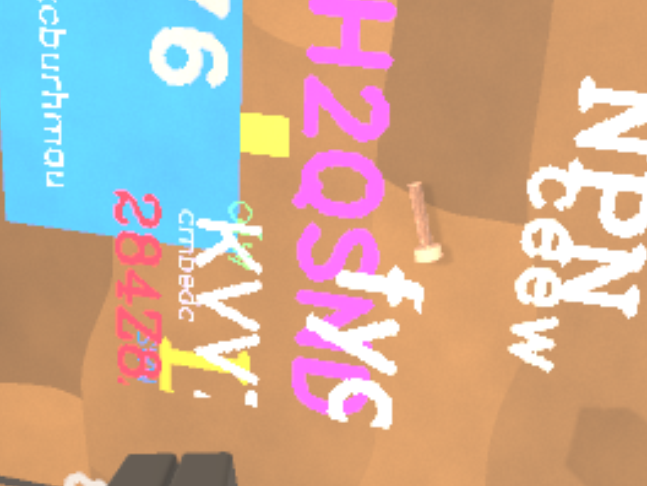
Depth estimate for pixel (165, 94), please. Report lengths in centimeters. The depth is 22.5 centimetres.
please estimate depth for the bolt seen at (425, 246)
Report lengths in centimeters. It's about 20.4 centimetres away.
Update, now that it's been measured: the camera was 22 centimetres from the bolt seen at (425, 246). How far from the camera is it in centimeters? The depth is 22 centimetres.
